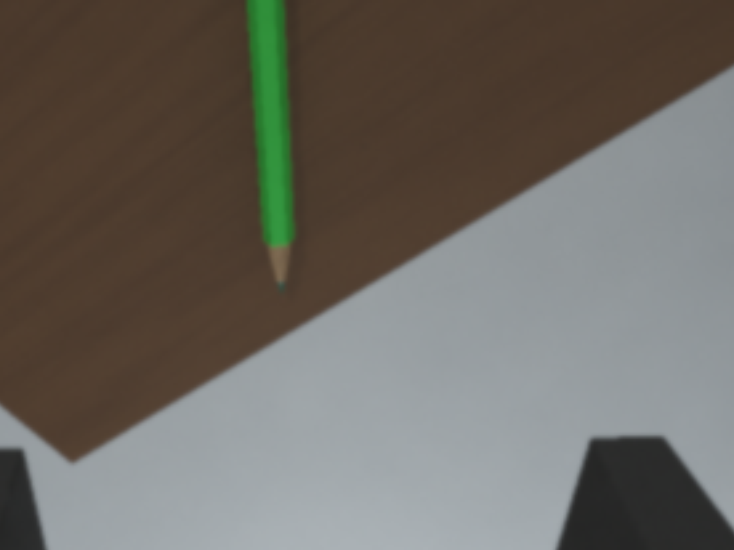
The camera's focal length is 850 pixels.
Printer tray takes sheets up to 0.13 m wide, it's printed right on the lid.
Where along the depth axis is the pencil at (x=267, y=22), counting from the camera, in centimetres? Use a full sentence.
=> Measured from the camera, the pencil at (x=267, y=22) is 23.8 cm away.
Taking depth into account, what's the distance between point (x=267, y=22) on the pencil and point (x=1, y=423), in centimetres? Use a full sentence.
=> Measured point to point, point (x=267, y=22) on the pencil and point (x=1, y=423) are 18.2 cm apart.
